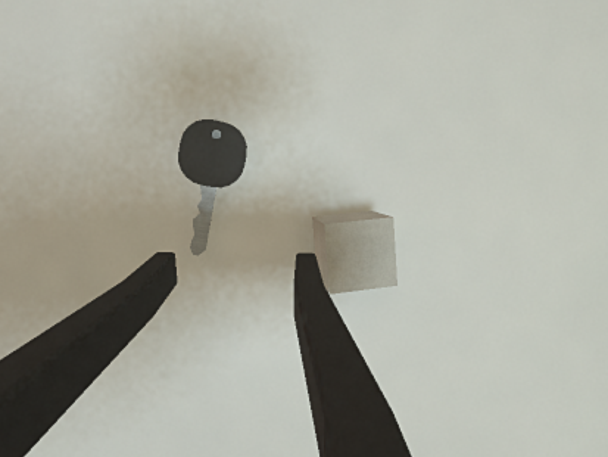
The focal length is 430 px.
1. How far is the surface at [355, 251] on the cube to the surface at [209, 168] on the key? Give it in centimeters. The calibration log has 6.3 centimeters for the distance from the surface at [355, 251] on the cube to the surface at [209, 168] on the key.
6.3
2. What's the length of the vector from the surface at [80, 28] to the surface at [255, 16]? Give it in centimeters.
6.3
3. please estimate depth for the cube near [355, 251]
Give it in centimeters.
15.2
